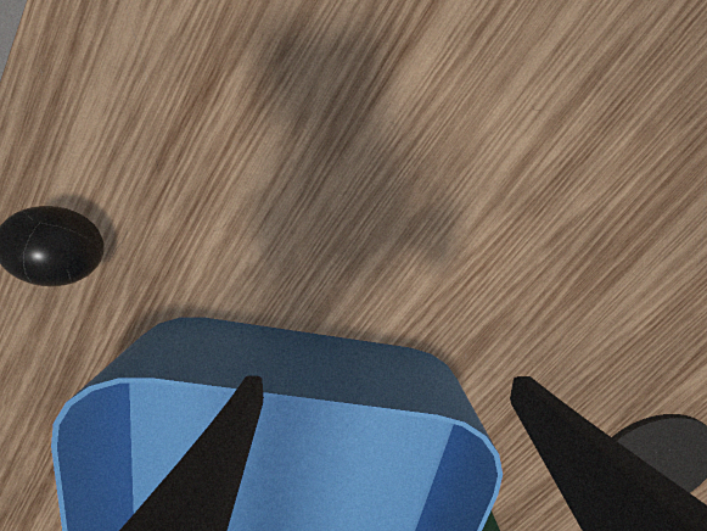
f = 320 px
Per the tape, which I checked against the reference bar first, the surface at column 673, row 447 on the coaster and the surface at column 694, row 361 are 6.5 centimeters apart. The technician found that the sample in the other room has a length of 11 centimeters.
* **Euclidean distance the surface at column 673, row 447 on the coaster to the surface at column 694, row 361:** 6.5 centimeters
